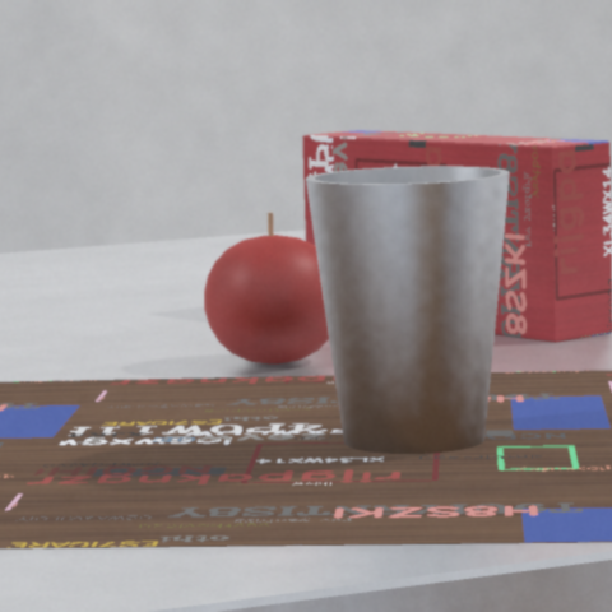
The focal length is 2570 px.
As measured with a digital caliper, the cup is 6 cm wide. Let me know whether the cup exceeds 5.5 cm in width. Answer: Yes
